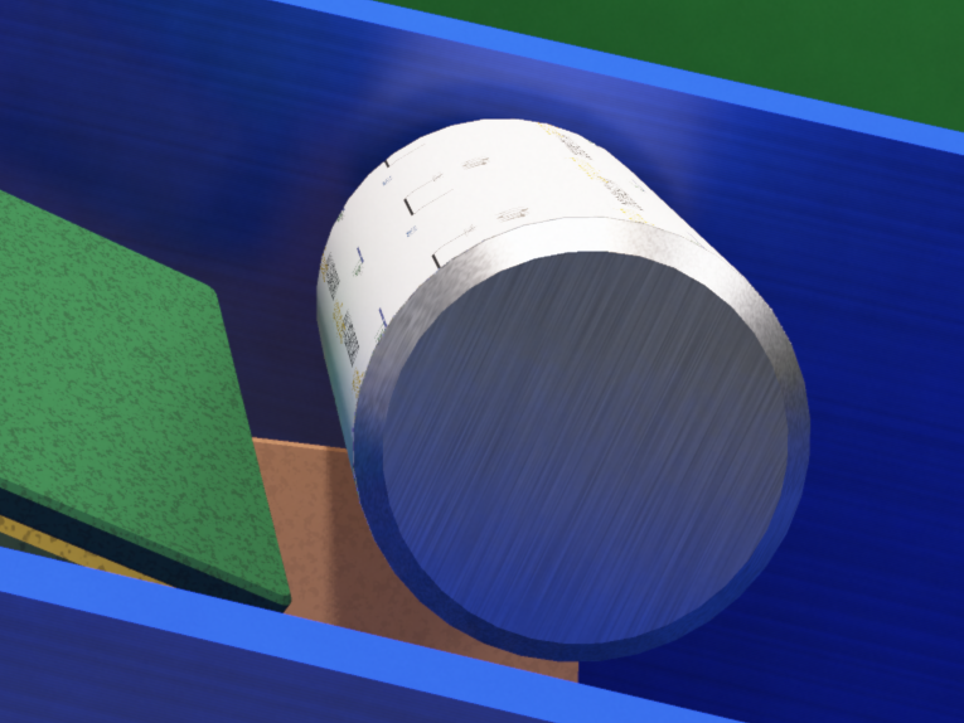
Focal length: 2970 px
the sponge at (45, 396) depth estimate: 46.2 cm.
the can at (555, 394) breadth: 6.5 cm.
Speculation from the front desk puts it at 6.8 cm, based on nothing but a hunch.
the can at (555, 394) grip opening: 6.5 cm.
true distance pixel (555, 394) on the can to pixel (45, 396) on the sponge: 8.4 cm.
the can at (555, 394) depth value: 42.3 cm.
